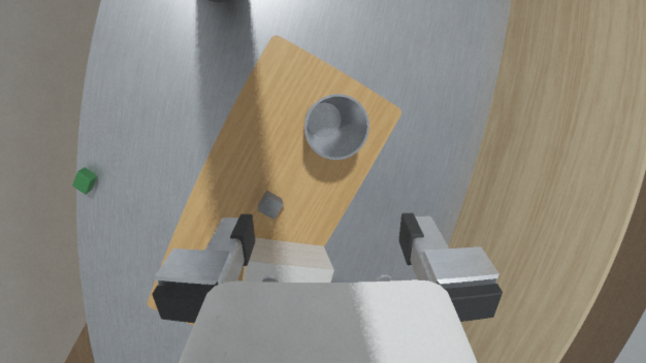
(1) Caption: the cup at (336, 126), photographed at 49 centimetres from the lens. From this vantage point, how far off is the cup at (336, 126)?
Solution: 49 centimetres
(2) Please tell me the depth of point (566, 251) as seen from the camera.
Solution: 50.1 centimetres
